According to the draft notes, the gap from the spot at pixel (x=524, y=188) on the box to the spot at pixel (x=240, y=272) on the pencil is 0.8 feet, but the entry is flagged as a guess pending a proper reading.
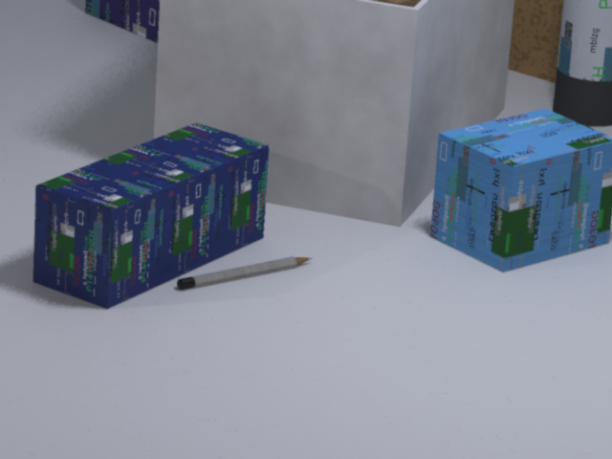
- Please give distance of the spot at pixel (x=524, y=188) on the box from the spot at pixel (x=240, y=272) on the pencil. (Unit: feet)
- 0.7 feet
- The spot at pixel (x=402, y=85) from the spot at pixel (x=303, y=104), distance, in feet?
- 0.3 feet
